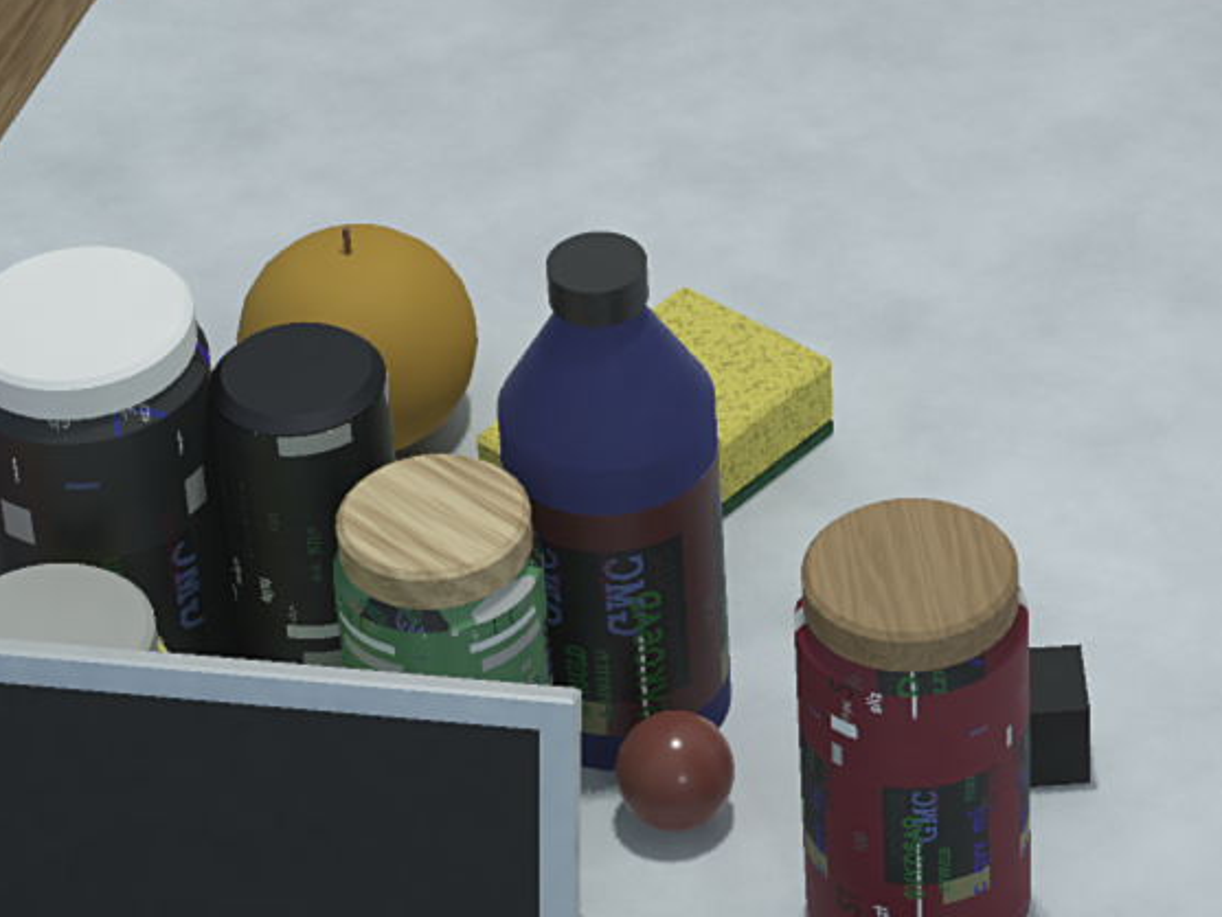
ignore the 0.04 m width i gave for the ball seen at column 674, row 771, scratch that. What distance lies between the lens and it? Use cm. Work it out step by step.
True size ≈ 3.5 cm
Endpoints: (617, 771), (733, 771)
Size in pixels = 733 - 617 = 116 px
Focal length ≈ 4900 px
Depth = focal length * true size / size in pixels = 4900 * 3.5 / 116 = 147.8 cm
